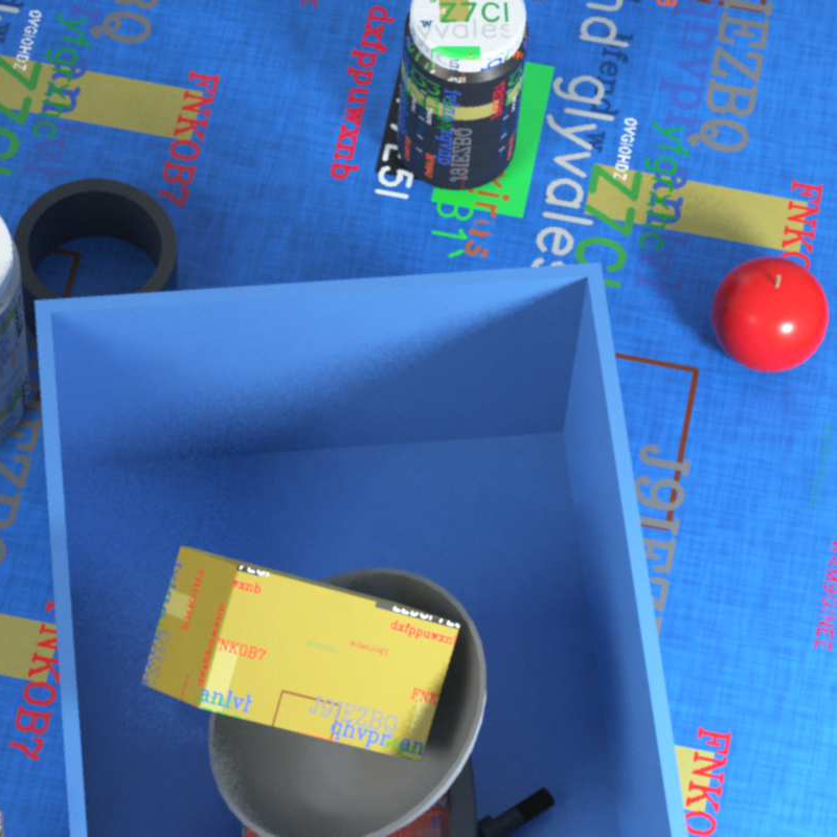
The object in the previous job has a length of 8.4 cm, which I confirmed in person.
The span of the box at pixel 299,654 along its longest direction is 15 cm.
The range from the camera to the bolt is 206 cm.
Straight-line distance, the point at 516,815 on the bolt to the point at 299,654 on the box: 22 cm.
